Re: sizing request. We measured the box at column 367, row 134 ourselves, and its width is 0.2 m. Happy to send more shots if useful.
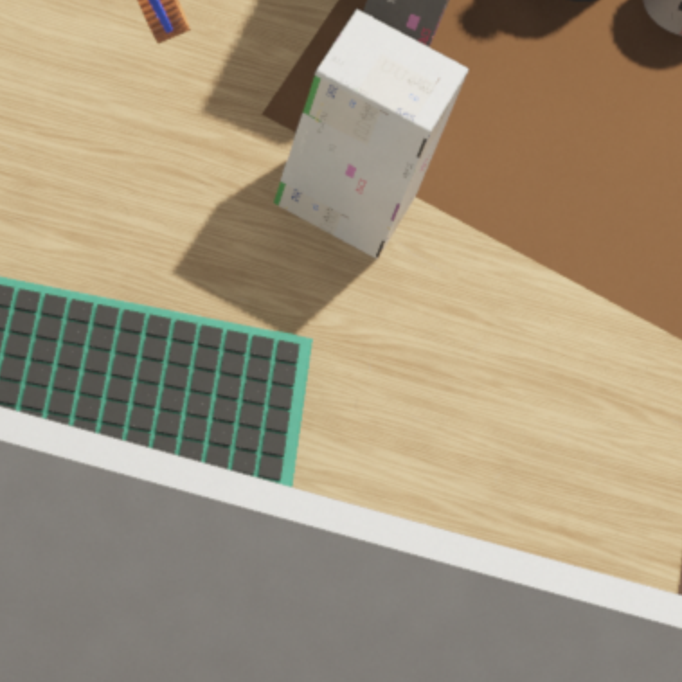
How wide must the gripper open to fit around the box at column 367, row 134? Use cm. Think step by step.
Real span ≈ 20.0 cm, as given
So the width is 20.0 cm.
